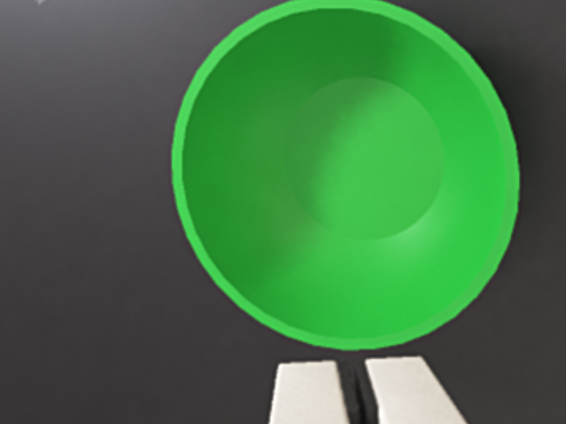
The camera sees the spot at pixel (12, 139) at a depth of 28 cm.
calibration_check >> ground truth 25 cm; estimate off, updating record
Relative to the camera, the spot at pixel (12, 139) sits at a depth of 25 cm.
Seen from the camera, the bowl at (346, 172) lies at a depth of 21 cm.
